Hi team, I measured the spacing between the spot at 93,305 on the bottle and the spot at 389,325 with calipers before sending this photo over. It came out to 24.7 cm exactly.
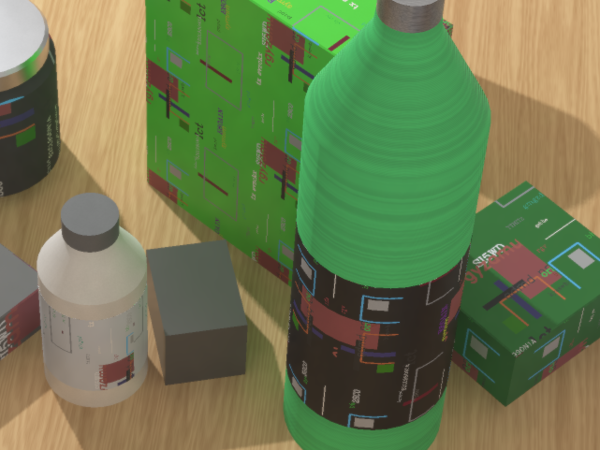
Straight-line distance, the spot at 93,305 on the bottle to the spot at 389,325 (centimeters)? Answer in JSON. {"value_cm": 24.7}
